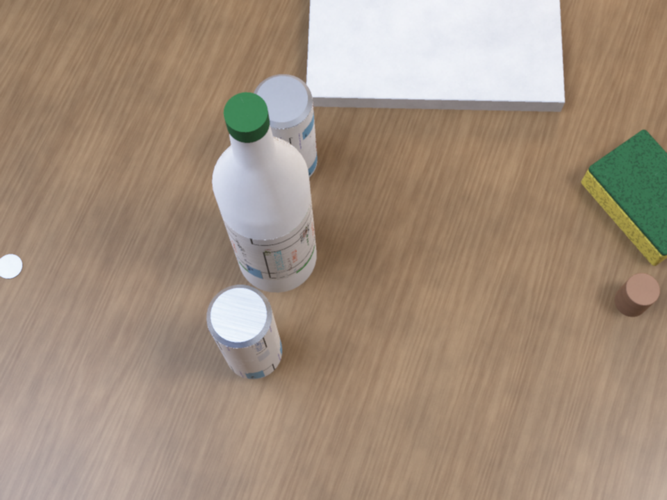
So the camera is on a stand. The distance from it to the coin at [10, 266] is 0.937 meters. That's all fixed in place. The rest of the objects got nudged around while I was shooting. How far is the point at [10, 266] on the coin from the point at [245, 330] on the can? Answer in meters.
It comes to 0.294 meters.
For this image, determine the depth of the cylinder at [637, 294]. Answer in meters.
Depth: 0.877 meters.
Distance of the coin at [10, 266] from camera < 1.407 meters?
Yes
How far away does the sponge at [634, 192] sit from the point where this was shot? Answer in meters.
The depth is 0.914 meters.
